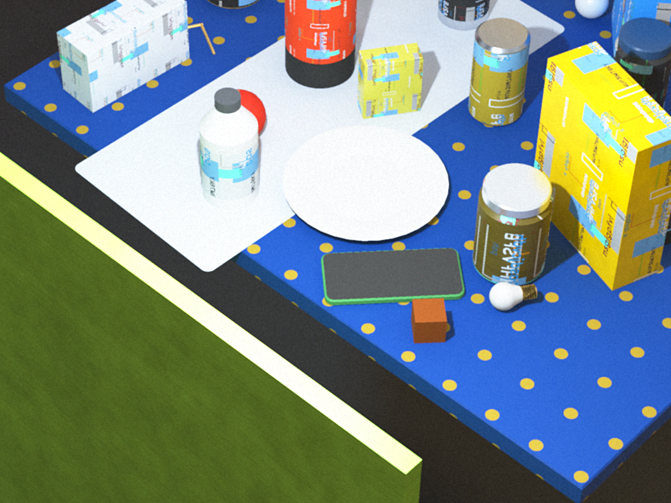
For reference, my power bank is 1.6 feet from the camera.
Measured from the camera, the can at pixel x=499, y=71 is 7 feet away.
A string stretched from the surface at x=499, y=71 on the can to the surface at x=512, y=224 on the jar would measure 1 foot.
